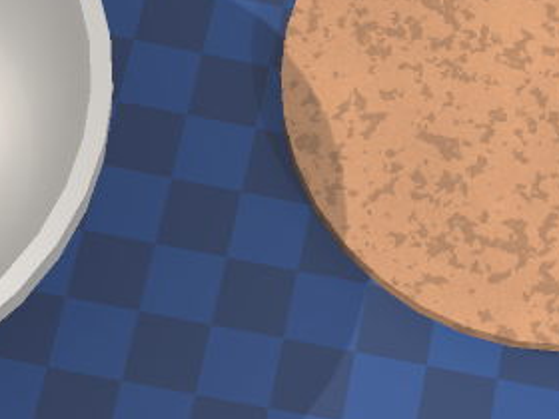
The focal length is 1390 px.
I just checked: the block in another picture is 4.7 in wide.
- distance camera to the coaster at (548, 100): 9.5 in
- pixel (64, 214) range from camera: 7.9 in
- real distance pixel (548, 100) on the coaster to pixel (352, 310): 2 in
